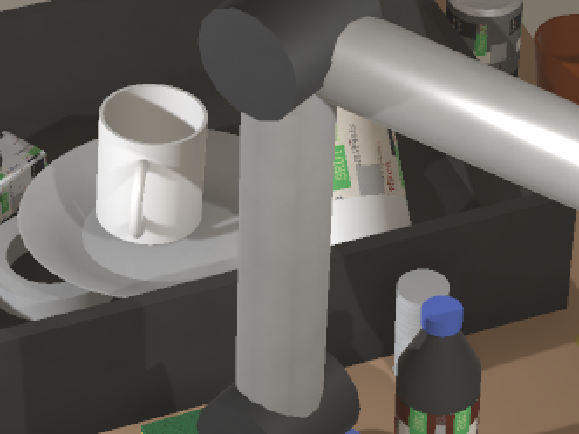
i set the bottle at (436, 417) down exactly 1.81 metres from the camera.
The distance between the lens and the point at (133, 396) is 1.93 metres.
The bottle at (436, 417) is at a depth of 1.81 metres.
